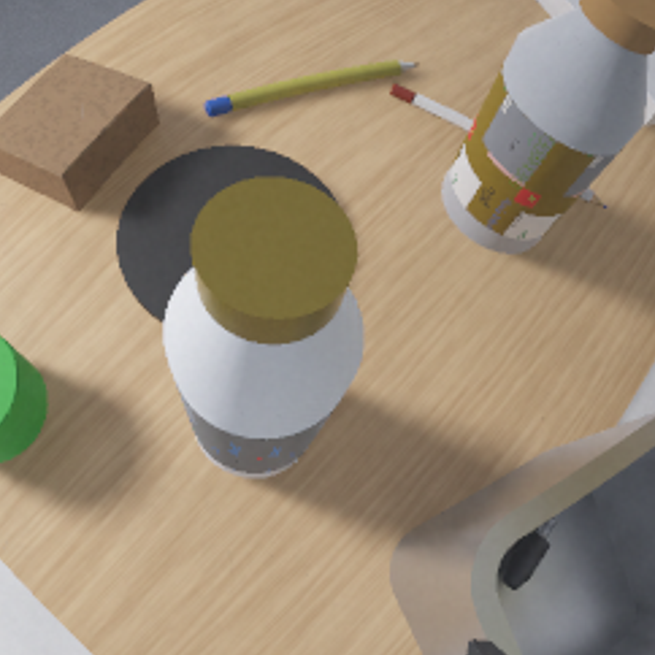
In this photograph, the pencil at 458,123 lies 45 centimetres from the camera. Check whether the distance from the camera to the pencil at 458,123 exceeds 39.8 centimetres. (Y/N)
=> Y
